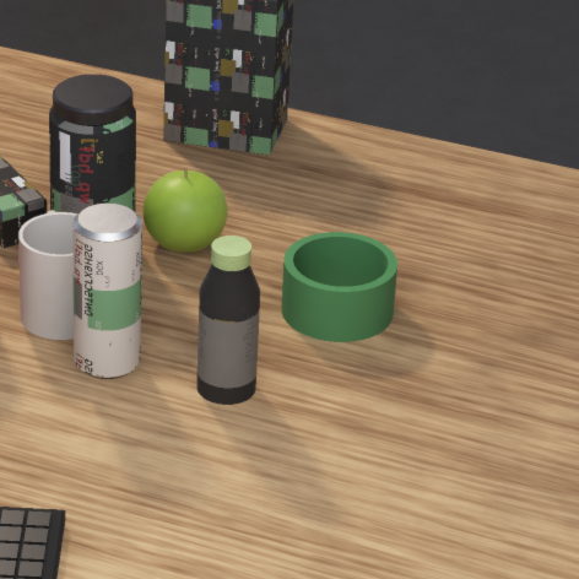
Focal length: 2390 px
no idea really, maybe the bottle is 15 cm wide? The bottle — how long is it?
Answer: 14 cm
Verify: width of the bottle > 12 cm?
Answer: nope
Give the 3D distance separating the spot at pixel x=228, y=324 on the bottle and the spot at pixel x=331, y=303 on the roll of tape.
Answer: 13 cm
